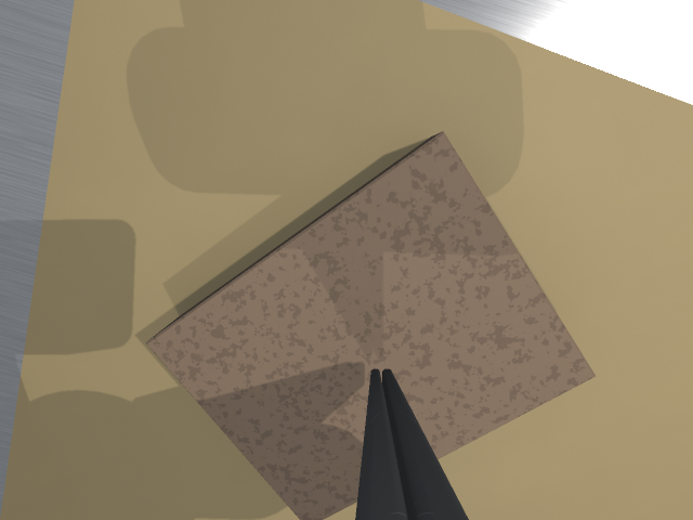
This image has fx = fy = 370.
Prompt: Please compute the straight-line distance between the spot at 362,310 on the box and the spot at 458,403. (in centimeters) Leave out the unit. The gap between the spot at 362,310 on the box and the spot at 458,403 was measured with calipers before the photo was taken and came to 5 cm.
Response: 5

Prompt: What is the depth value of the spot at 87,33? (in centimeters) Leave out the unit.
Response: 13.8

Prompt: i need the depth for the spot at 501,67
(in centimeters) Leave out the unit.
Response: 13.3

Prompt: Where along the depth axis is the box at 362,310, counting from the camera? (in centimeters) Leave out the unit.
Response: 12.9

